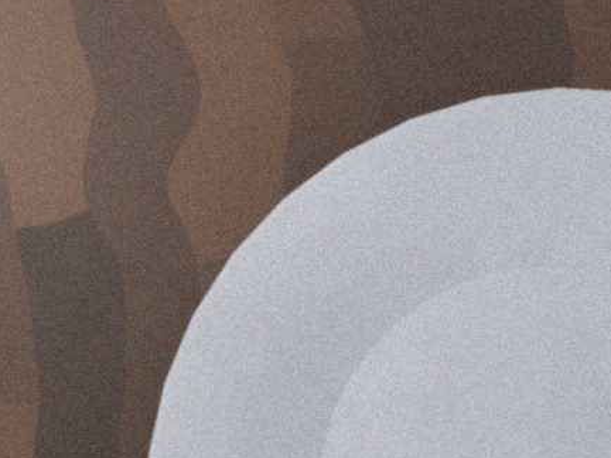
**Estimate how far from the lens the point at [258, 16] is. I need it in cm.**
Approximately 22 centimeters.

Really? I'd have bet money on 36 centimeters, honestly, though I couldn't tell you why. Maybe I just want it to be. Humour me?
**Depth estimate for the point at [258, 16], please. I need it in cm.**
Estimated at 22 centimeters.

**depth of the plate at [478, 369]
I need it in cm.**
It's about 21 centimeters away.

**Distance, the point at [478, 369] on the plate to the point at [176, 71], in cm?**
Approximately 15 centimeters.

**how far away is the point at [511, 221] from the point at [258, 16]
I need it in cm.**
~11 centimeters

